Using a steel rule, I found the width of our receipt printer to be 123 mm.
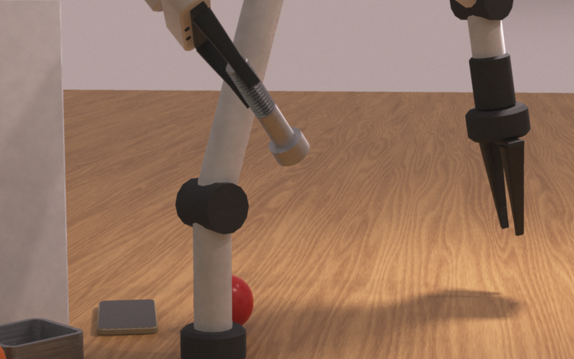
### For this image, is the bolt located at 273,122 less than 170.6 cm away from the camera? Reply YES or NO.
YES.

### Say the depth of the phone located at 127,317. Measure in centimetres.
148.6

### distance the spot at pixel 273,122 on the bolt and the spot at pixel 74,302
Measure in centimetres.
63.5

